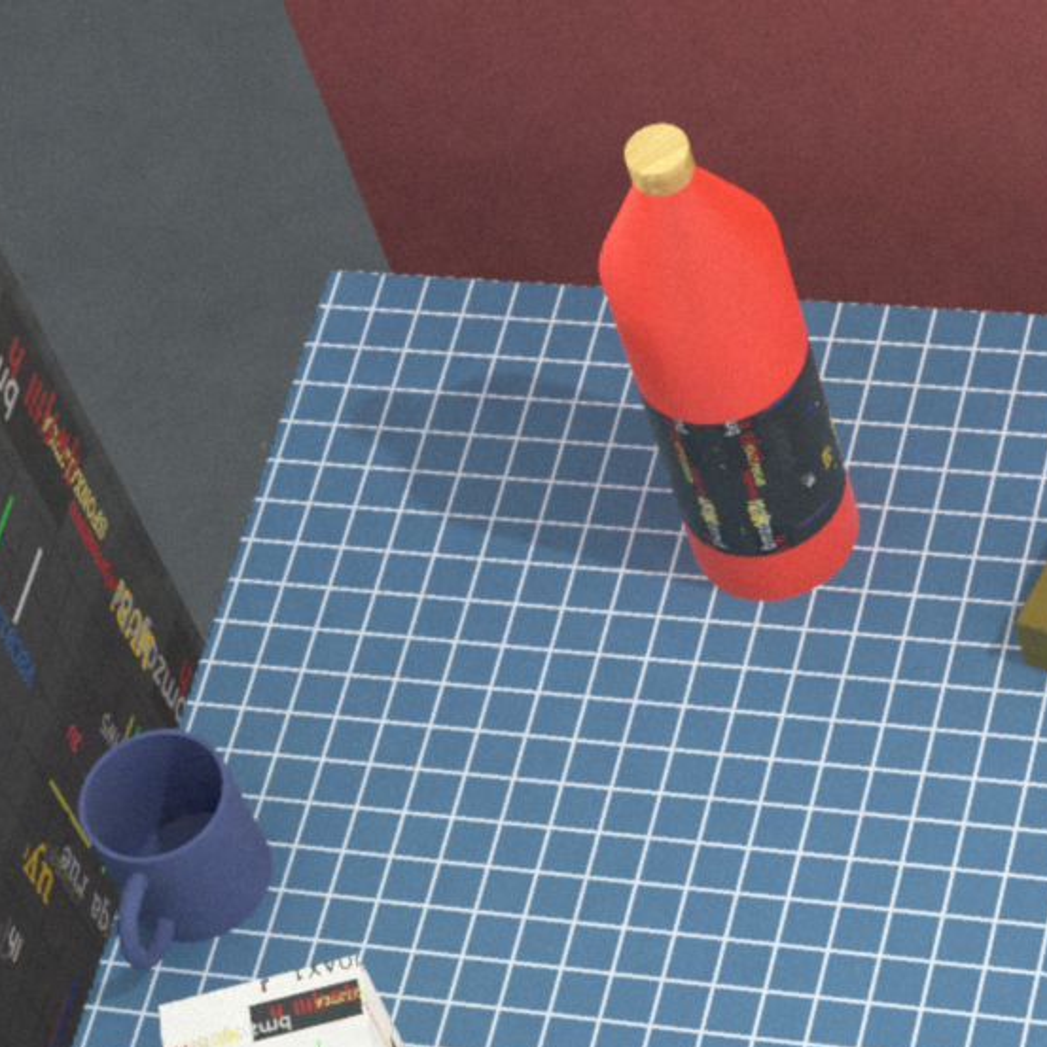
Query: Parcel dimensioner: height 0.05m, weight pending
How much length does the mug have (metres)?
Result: 0.11m
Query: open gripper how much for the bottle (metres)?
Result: 0.09m
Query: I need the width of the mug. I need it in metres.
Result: 0.08m
